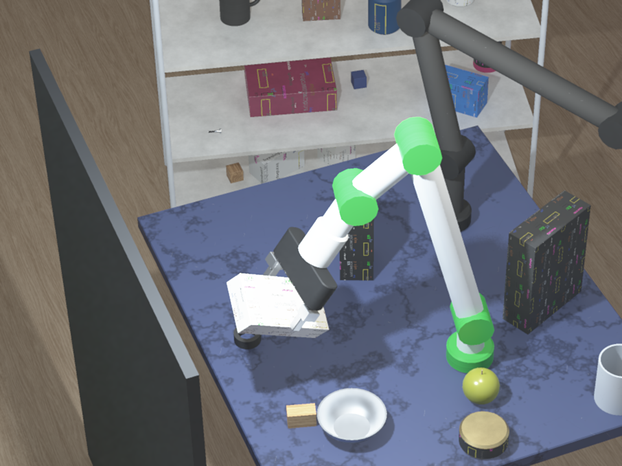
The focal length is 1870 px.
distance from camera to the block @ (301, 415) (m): 3.2
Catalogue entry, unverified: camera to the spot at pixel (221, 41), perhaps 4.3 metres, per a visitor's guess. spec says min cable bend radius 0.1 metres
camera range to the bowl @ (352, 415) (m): 3.3
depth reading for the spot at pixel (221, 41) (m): 4.2
